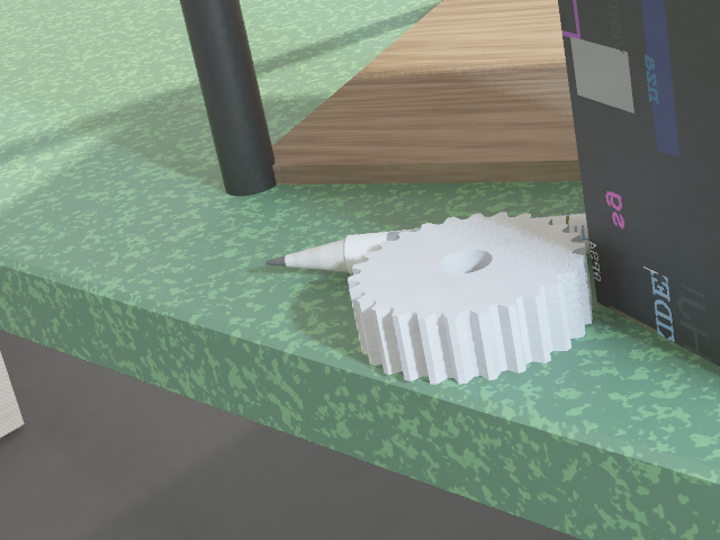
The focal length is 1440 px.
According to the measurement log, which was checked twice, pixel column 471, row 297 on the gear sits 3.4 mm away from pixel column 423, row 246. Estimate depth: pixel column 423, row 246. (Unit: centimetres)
35.6 centimeters

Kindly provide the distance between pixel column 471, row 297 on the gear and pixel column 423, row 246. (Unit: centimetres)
It looks closer to 3.4 centimeters, so I'd double-check that 3.4 mm.

